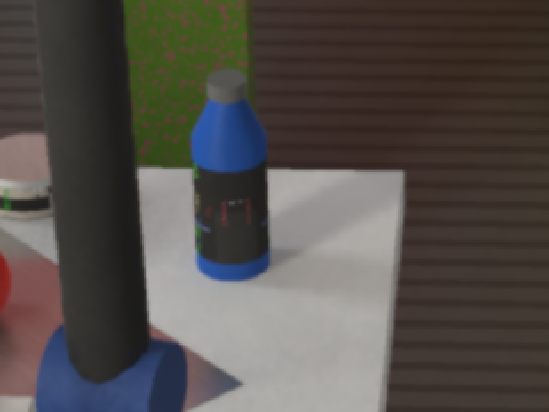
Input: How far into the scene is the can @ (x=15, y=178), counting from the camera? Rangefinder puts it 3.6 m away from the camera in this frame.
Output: 3.6 m, going by the figure you gave.
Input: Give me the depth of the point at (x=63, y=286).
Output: The depth is 2.95 m.
